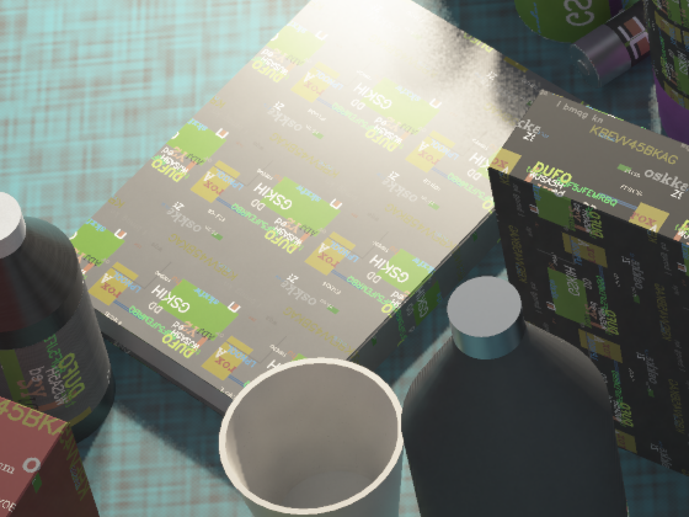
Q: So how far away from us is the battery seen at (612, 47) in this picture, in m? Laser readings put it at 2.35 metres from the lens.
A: 2.35
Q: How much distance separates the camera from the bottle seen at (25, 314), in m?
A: 2.2
